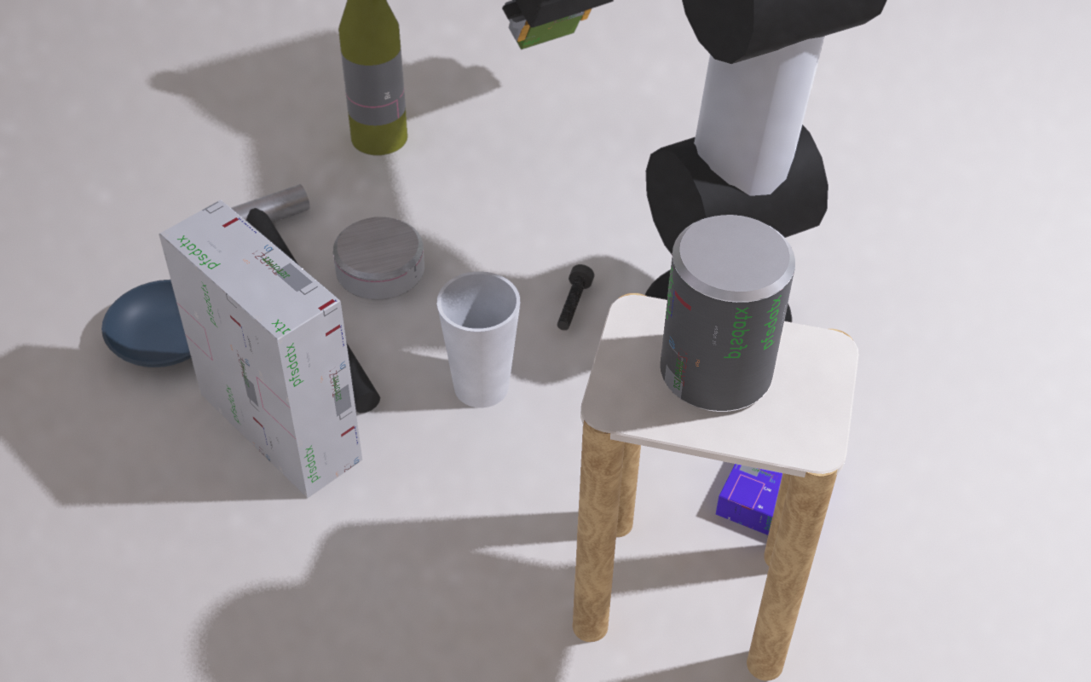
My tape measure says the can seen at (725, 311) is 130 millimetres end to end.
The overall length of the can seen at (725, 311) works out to 130 millimetres.
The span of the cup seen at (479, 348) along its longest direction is 125 millimetres.
